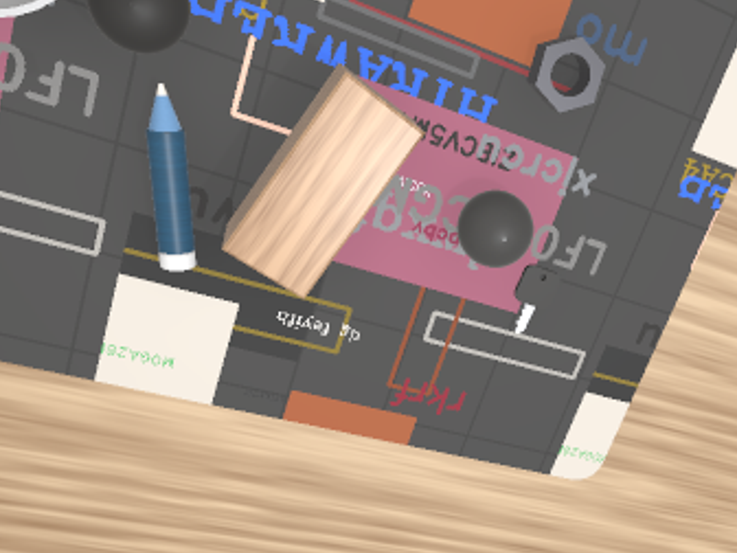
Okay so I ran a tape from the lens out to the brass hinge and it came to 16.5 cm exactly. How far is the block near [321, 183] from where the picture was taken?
38.2 cm
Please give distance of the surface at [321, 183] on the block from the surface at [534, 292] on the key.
14.3 cm
